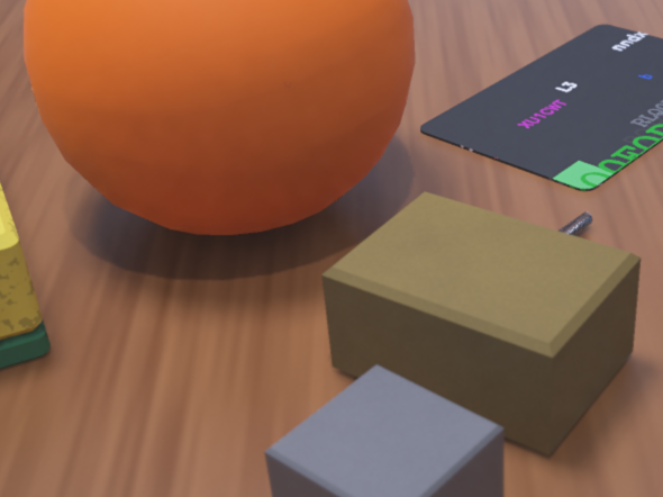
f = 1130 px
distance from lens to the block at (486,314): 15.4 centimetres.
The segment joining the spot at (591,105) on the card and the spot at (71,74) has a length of 11.6 centimetres.
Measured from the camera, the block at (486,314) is 15.4 centimetres away.
